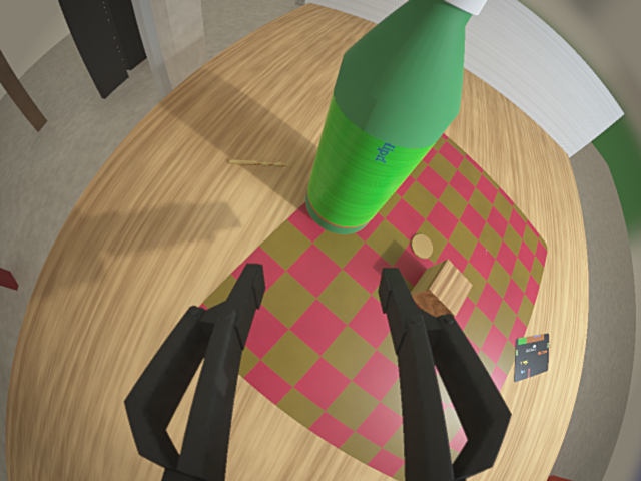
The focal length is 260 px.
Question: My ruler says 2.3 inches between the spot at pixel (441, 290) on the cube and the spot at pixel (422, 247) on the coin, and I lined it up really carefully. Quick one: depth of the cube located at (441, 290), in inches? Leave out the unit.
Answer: 7.5

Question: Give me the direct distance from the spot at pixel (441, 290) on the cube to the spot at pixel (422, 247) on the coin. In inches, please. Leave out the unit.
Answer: 2.3

